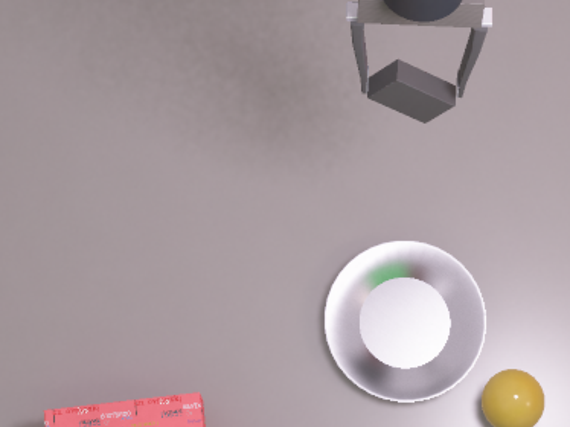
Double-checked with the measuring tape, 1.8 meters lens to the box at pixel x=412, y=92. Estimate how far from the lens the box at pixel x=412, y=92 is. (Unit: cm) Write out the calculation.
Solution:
Distance ≈ 180.0 cm (as stated)
No estimate is needed, so the answer is 180.0 cm.
